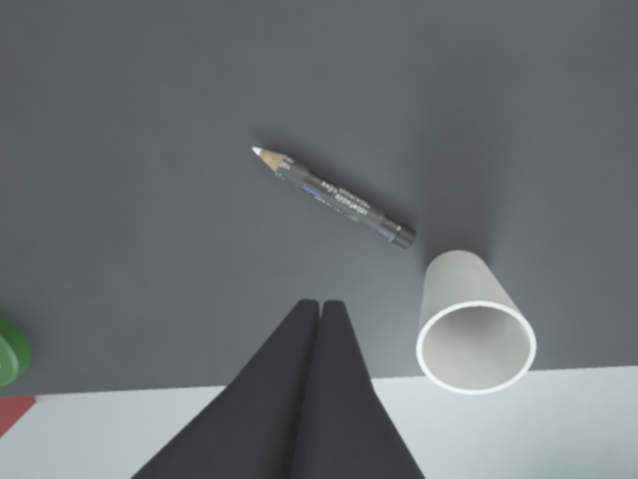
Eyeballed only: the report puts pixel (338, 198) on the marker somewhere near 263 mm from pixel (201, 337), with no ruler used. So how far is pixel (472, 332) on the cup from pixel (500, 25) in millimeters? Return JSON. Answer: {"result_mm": 223}
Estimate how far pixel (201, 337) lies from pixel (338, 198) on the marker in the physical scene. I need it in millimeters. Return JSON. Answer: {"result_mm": 210}
